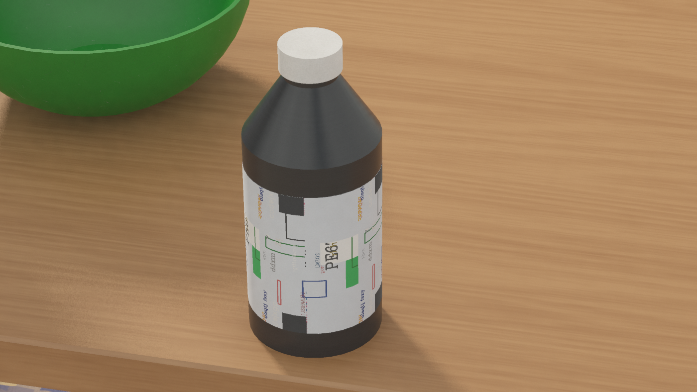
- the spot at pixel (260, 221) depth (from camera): 966 mm.
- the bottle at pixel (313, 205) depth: 949 mm.
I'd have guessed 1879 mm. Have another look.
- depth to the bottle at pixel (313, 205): 949 mm.
